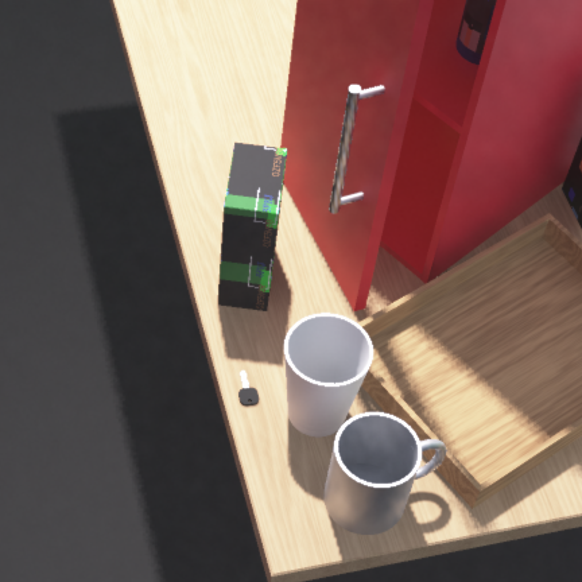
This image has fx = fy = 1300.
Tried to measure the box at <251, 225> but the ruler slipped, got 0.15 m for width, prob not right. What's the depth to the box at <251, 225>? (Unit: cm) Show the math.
Real size ≈ 5.5 cm
Endpoints: (223, 223), (276, 229)
Size in pixels = √((276 - 223)² + (229 - 223)²) = 53 px
Depth = focal length × real size / size in pixels = 1300 × 5.5 / 53 = 134.9 cm
